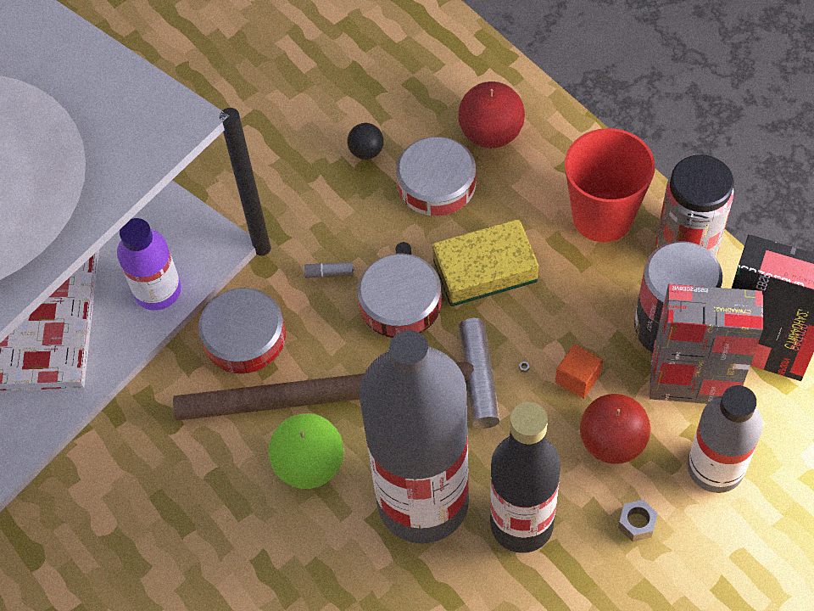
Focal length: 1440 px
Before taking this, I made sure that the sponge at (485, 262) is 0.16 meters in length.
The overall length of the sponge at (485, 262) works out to 0.16 meters.
